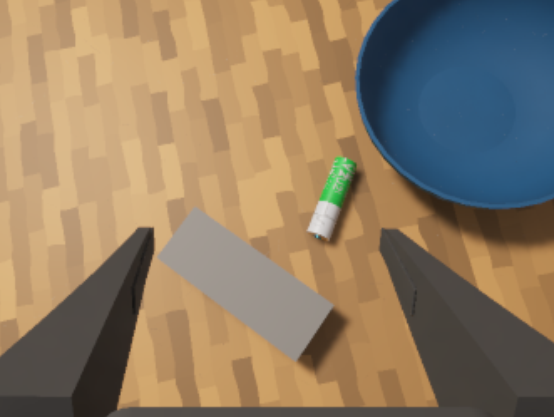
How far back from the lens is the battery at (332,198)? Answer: Estimated at 44.5 cm.
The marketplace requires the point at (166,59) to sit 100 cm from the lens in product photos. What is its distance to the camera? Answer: It's about 49.6 cm away.
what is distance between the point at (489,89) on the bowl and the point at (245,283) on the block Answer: My estimate is 25.5 cm.
